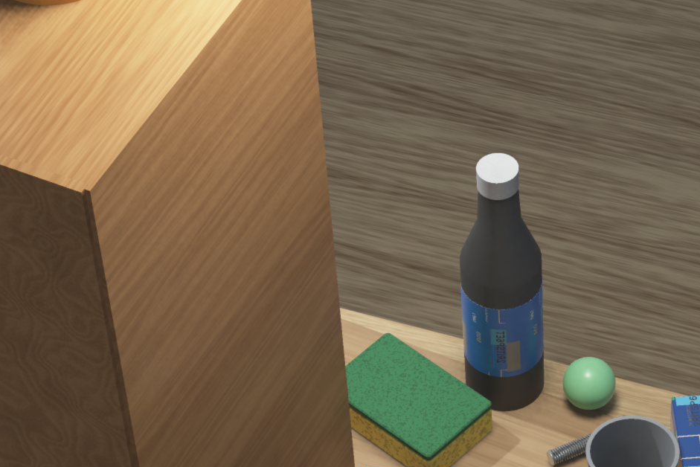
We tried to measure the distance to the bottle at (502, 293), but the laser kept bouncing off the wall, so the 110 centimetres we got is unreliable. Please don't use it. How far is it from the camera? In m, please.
2.11
